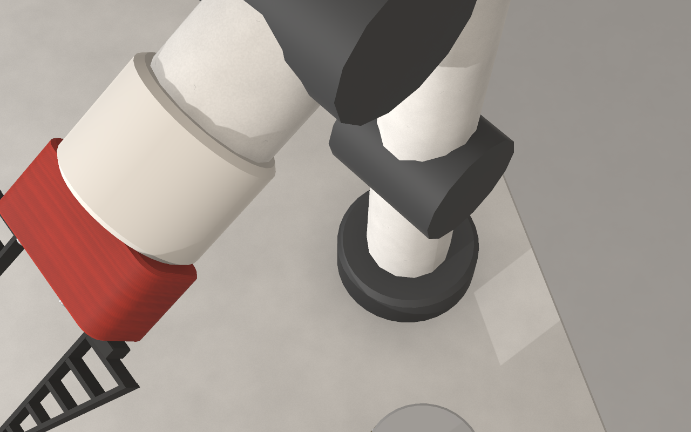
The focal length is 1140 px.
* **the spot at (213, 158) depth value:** 42cm
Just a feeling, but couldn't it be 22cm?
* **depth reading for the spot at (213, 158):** 42cm
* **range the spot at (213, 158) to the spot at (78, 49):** 57cm
